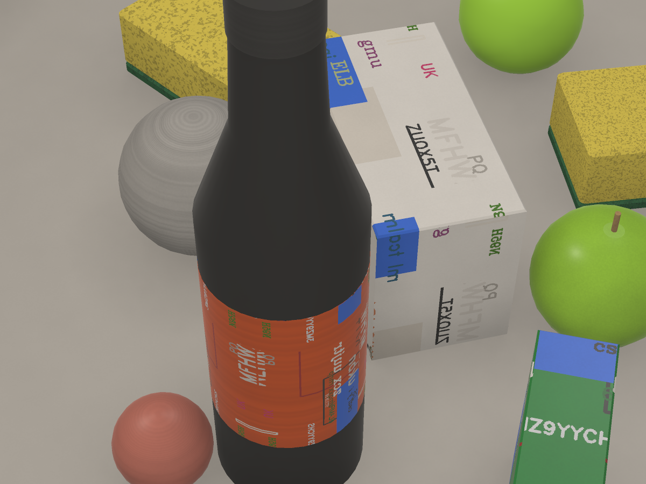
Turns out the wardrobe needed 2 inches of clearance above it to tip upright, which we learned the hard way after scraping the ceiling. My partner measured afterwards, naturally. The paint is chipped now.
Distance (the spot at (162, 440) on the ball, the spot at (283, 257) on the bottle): 5 inches
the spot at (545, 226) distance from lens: 24 inches
